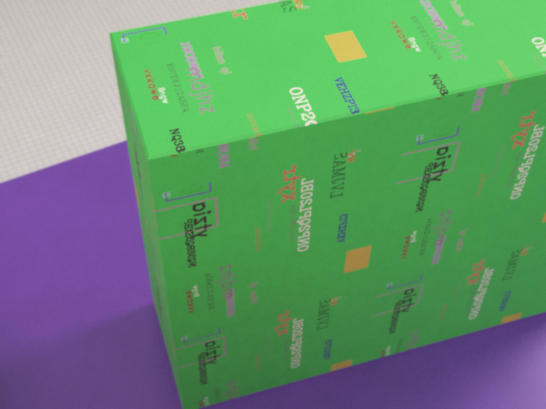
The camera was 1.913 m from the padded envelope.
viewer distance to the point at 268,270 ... 0.322 m
